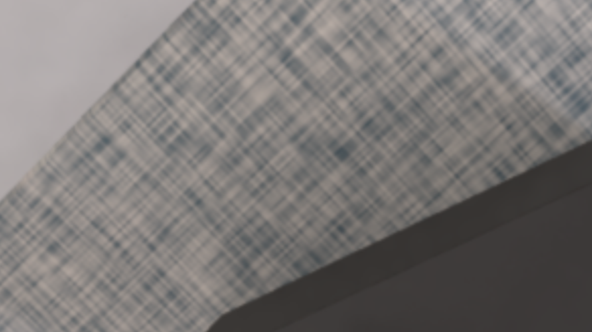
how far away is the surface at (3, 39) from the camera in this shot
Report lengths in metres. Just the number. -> 0.999
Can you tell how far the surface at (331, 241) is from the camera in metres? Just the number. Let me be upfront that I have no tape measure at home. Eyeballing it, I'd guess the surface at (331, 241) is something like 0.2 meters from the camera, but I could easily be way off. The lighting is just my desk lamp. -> 0.19
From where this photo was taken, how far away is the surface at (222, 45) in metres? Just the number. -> 0.189
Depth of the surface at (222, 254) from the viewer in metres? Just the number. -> 0.195
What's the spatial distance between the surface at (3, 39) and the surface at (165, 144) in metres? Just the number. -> 0.876
